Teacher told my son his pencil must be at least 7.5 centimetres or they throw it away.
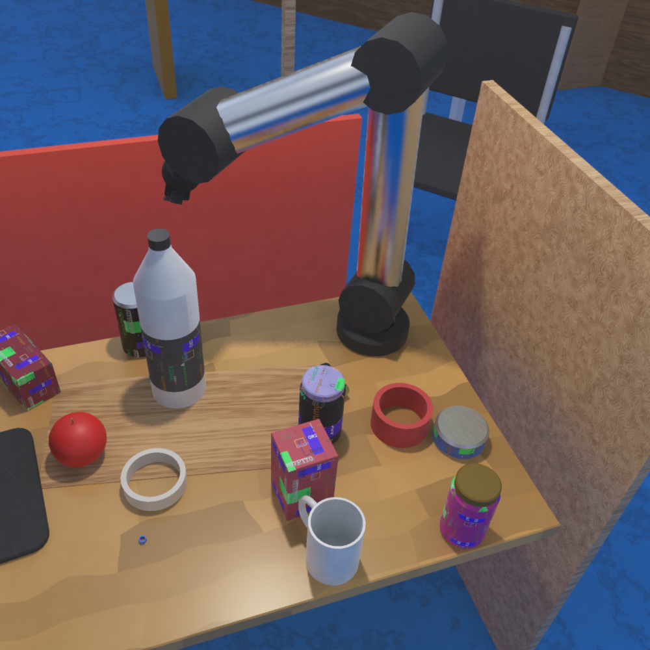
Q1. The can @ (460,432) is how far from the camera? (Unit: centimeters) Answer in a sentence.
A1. The camera is 106.5 centimetres from the can @ (460,432).

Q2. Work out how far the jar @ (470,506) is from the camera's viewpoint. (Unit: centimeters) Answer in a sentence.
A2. That's 89.2 centimetres.

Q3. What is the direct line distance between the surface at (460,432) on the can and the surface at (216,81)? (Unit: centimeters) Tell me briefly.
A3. About 283.4 centimetres apart.

